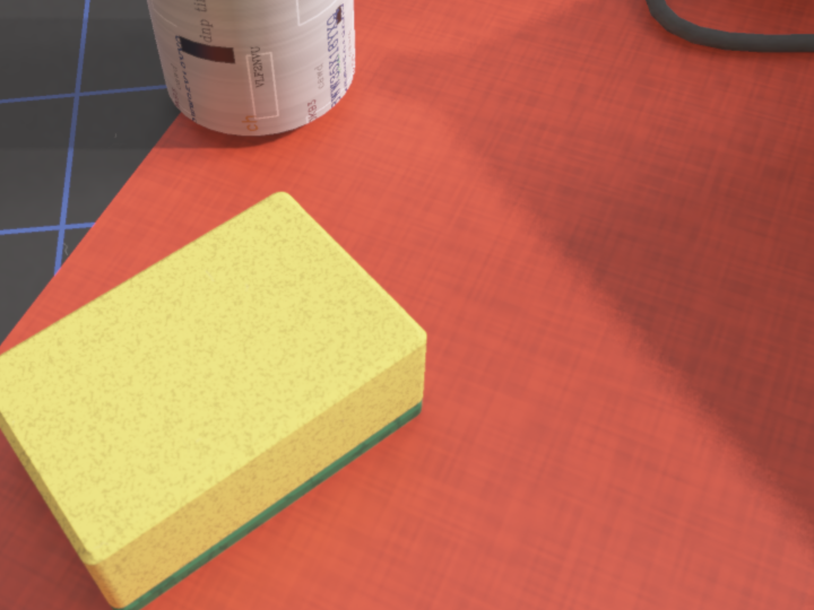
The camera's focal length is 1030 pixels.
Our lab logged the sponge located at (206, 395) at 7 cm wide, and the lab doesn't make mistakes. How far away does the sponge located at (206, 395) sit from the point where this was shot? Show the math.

True size ≈ 7.0 cm, as given
Edges: (44, 498), (382, 289)
Size in the image = √((382 − 44)² + (498 − 289)²) = 397 px
Distance = focal length × true size / size in the image = 1030 × 7.0 / 397 = 18.2 cm
